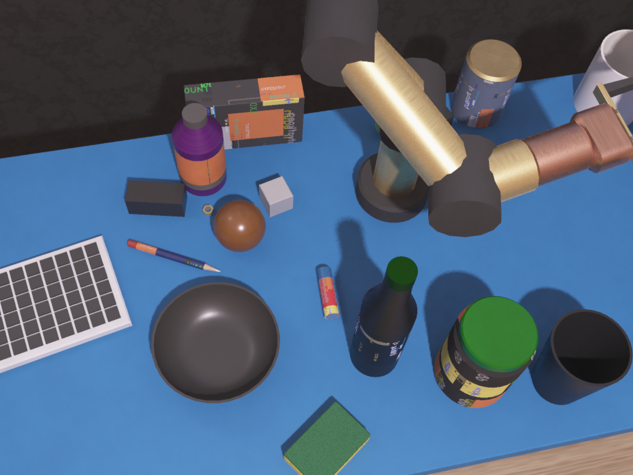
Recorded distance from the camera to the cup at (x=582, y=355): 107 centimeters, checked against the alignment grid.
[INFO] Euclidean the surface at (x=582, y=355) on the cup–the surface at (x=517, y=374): 17 centimeters
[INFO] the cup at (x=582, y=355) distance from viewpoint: 107 centimeters
